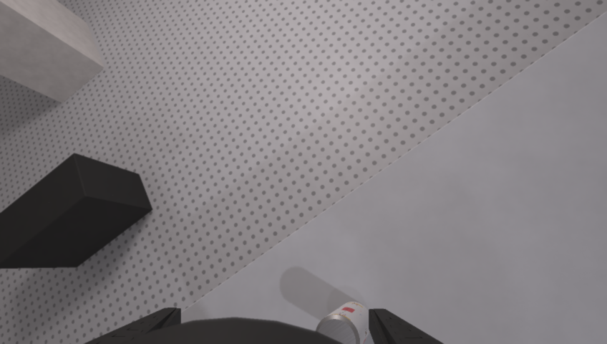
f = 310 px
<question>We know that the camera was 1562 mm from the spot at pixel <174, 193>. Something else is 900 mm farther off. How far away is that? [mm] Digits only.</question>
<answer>2462</answer>
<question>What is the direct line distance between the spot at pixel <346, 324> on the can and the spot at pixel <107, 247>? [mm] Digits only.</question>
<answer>1667</answer>
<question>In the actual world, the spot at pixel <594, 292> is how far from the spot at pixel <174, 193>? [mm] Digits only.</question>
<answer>1560</answer>
